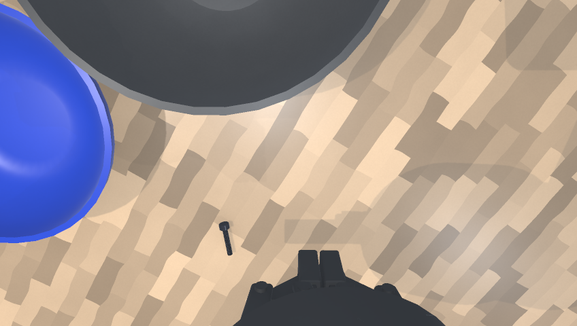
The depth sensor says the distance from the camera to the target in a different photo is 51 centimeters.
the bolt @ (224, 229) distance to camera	19 centimeters
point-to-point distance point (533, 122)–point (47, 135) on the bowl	25 centimeters
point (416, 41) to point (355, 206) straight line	9 centimeters
